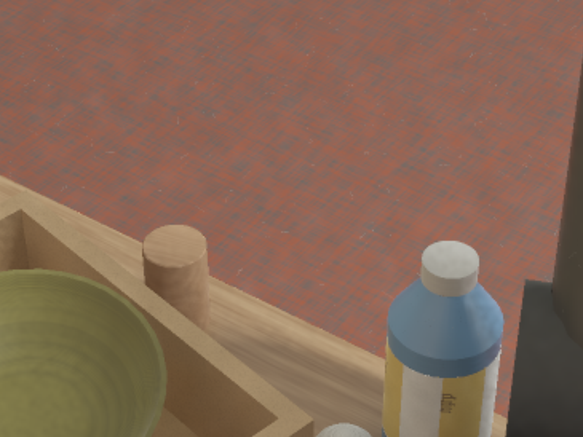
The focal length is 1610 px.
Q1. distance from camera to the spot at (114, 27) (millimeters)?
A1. The depth is 2619 millimeters.

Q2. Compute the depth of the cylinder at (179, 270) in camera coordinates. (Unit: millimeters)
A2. 962 millimeters, roughly.

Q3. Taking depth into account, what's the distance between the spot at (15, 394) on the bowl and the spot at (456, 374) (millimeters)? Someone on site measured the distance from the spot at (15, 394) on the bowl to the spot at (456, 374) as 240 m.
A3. It looks closer to 240 millimeters, so I'd double-check that 240 m.

